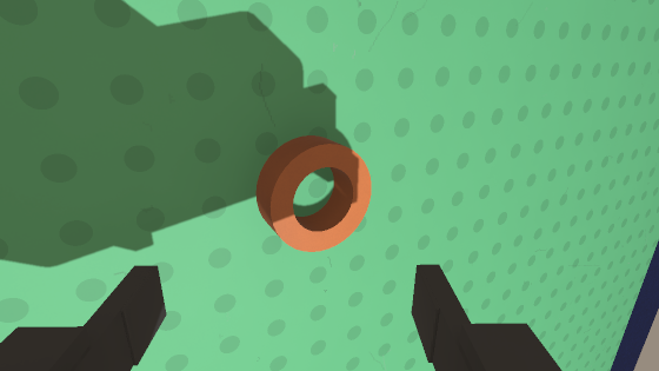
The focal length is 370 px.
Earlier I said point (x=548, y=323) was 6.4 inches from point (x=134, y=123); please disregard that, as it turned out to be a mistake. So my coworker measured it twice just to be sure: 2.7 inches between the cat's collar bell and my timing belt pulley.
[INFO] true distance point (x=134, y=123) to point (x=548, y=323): 16.7 inches
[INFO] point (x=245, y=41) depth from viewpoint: 6 inches
